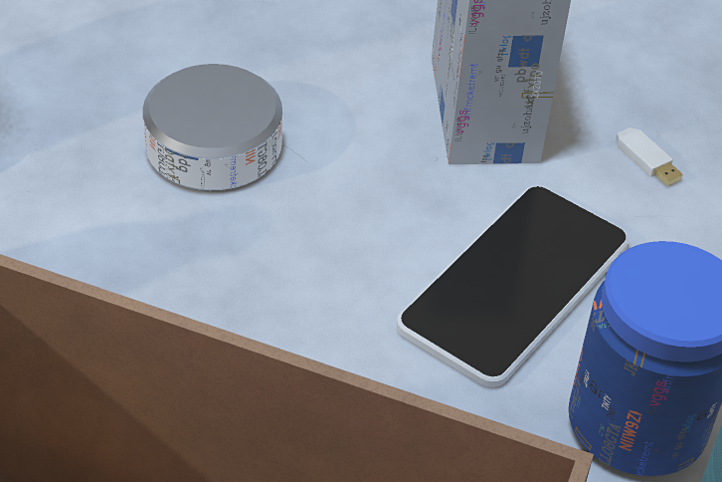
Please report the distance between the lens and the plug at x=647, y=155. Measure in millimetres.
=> The distance between the lens and the plug at x=647, y=155 is 947 mm.
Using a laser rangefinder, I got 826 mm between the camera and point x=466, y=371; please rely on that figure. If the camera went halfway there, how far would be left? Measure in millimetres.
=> That would be 413 mm.
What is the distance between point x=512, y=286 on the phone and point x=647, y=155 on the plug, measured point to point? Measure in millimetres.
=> The straight-line distance between point x=512, y=286 on the phone and point x=647, y=155 on the plug is 145 mm.
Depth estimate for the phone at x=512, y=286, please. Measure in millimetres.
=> The camera is separated from the phone at x=512, y=286 by 866 mm.
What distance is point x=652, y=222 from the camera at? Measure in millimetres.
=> Measured from the camera, point x=652, y=222 is 919 mm away.
